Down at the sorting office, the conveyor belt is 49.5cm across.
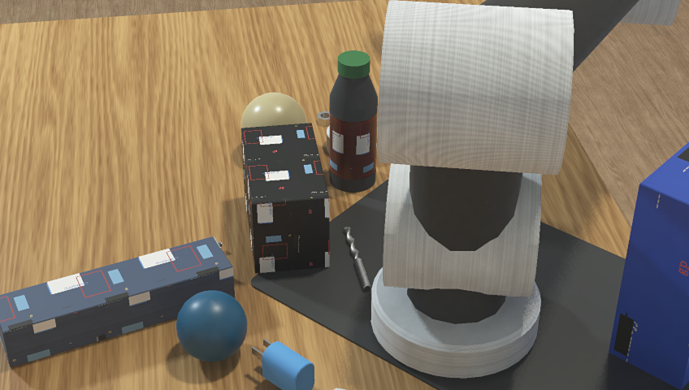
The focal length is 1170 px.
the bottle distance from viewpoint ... 109.3cm
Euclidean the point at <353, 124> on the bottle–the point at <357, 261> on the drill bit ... 13.6cm
